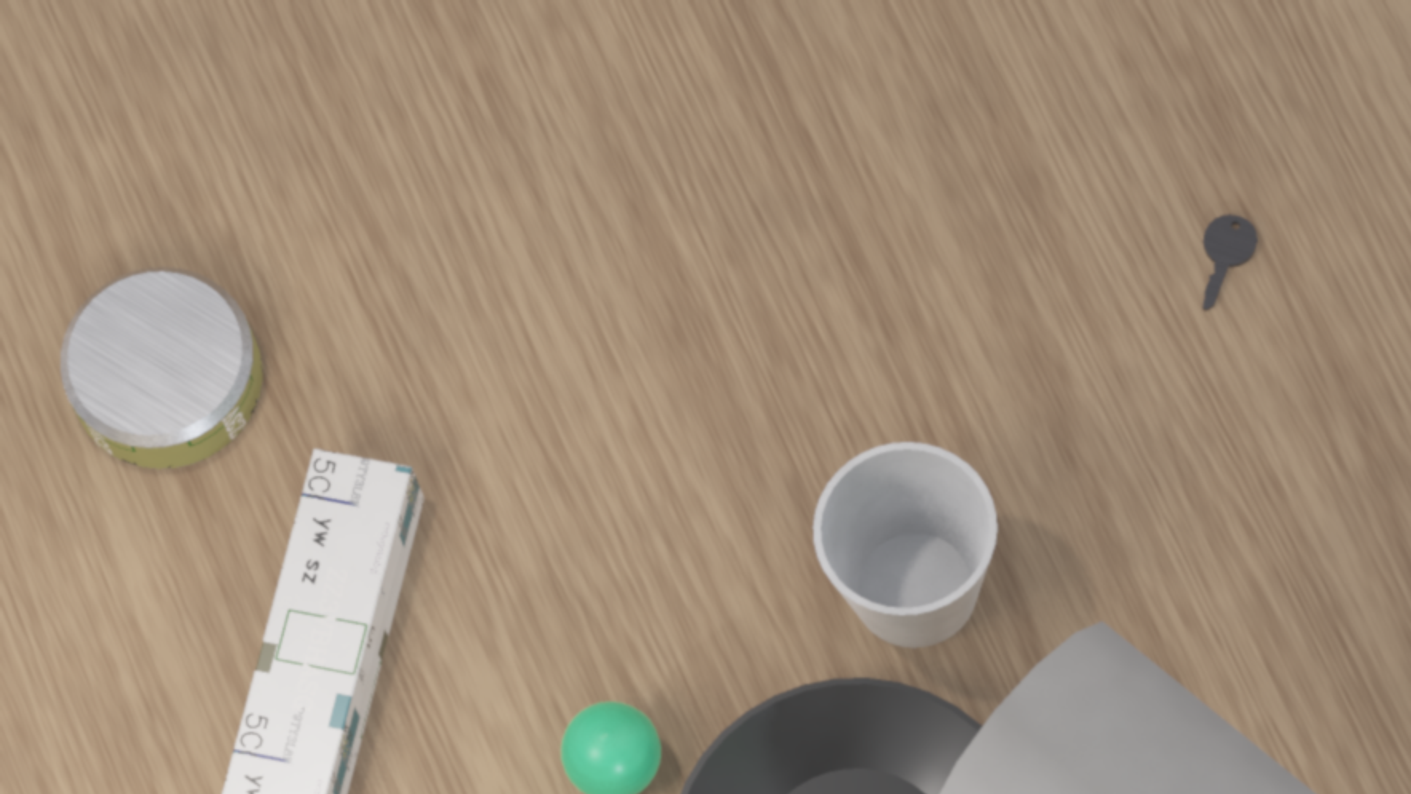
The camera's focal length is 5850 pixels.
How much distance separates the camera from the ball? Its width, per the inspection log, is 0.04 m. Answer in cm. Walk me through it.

Actual size = 4.0 cm (given)
Edges: (576, 786), (646, 715)
Size in the image = √((646 − 576)² + (786 − 715)²) = 100 px
Distance from the camera = focal length × actual size ÷ size in the image = 5850 × 4.0 ÷ 100 = 234.0 cm
